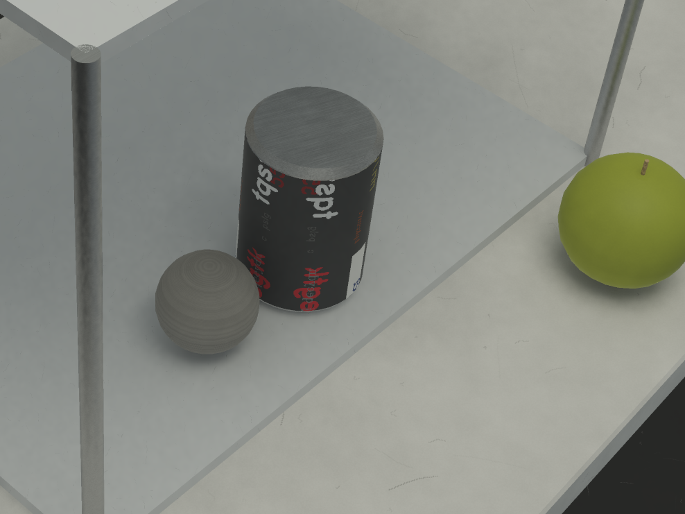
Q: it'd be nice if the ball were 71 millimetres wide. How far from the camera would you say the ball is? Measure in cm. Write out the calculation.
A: True span ≈ 5.5 cm
Edges: (155, 302), (259, 302)
Apparent span = 259 − 155 = 104 px
Focal length ≈ 1620 px
Depth = focal length × true span ÷ apparent span = 1620 × 5.5 ÷ 104 = 85.7 cm
